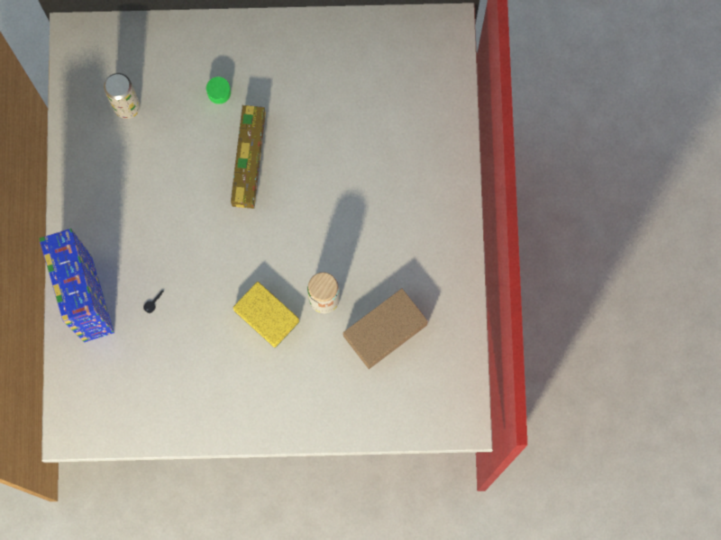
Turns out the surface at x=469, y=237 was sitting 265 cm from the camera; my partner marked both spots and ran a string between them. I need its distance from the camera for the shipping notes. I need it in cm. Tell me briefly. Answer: From what you told me, 265 cm.
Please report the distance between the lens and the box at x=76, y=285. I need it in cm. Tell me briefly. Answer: 244 cm.
